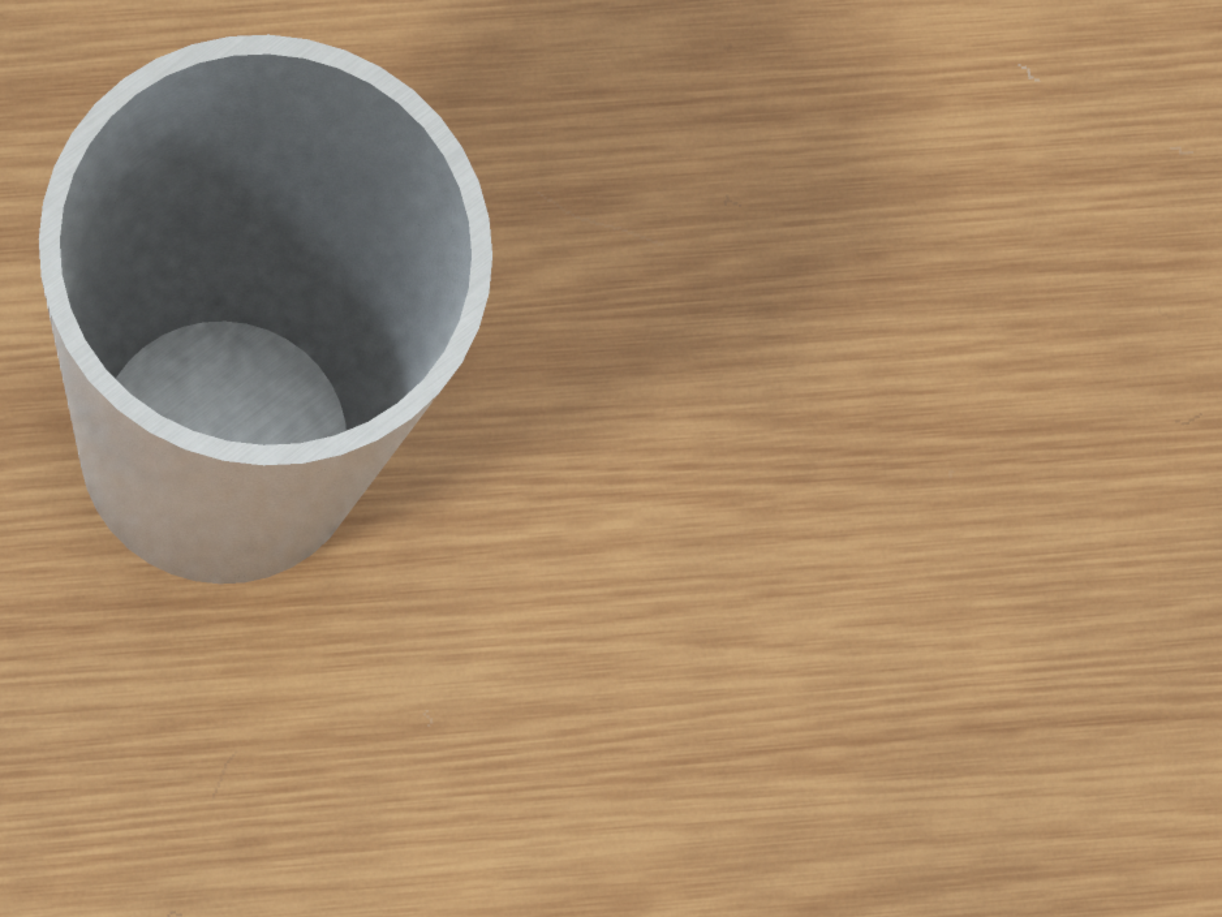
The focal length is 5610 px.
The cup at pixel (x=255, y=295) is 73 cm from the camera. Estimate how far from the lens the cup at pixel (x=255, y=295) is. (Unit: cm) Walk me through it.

Distance from the camera ≈ 73.0 cm (given)
Answer: 73.0 cm
